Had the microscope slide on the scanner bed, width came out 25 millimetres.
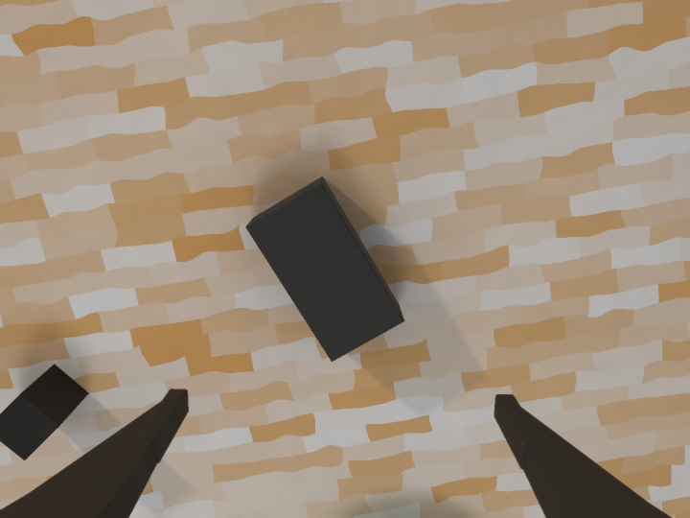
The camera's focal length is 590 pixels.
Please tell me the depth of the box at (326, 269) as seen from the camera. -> 286 millimetres
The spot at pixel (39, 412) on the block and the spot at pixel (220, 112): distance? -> 173 millimetres
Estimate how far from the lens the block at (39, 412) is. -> 293 millimetres
